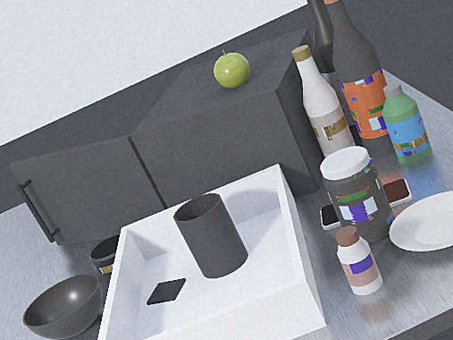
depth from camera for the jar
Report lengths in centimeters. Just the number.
109.5
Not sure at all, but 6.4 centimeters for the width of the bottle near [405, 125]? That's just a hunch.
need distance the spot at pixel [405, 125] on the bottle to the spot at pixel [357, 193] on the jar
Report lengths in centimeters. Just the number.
24.2
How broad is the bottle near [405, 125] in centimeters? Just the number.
5.9
